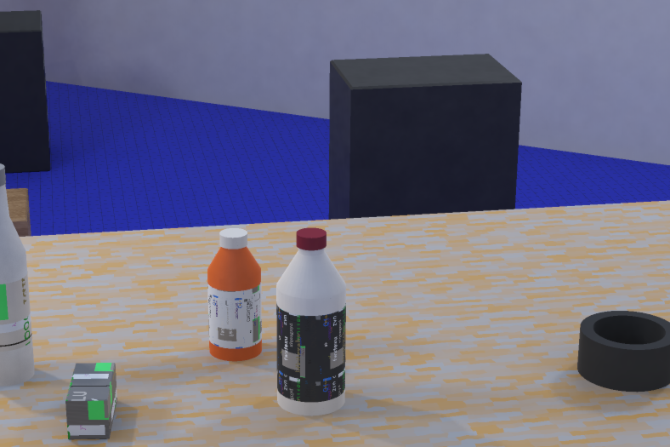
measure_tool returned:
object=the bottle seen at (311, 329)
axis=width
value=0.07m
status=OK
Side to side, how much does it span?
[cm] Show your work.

Physical size ≈ 7.0 cm (from the question)
There's nothing to calculate: the width is 7.0 cm.
